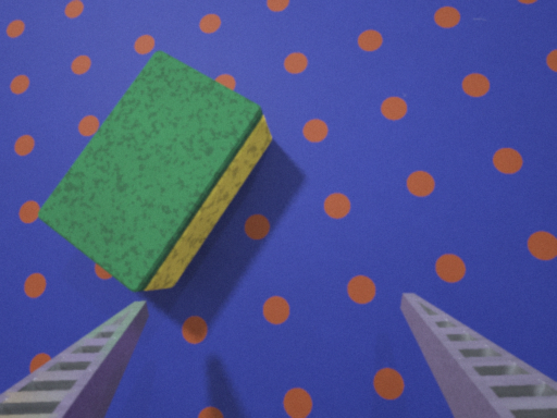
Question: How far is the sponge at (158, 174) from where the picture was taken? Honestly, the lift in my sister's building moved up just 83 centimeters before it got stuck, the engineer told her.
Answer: Estimated at 13 centimeters.

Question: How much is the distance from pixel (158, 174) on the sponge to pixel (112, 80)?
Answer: They're about 9 centimeters apart.

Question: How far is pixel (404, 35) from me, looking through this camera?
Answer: 16 centimeters from the camera.

